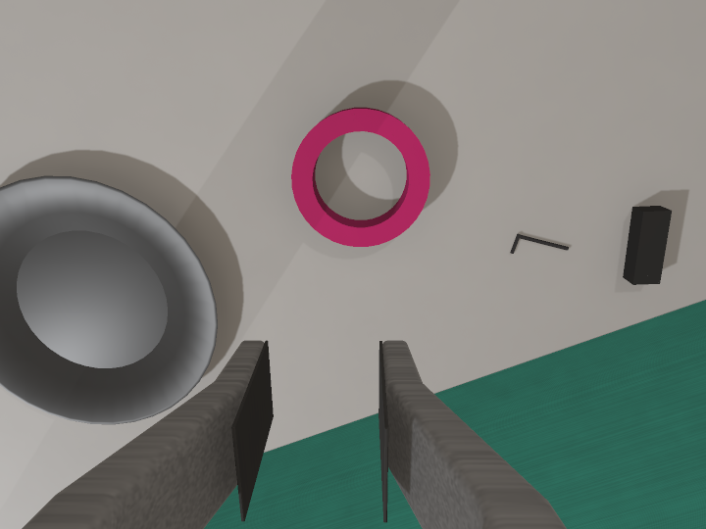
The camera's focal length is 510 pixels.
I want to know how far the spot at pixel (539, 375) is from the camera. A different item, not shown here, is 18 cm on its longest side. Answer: ~90.2 cm
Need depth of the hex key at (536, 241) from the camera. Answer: ~43.4 cm
